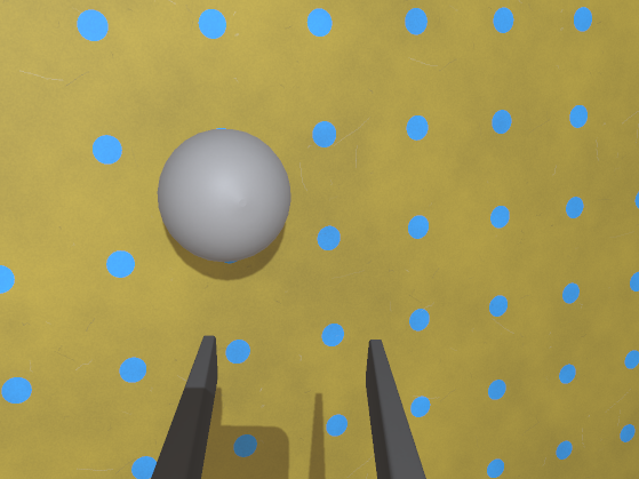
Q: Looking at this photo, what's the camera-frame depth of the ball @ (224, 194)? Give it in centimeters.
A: 22.1 cm.
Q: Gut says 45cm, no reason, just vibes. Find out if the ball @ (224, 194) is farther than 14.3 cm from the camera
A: Yep.
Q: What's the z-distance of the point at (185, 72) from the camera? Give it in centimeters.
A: 25.8 cm.
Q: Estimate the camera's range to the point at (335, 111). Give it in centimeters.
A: 28.5 cm.
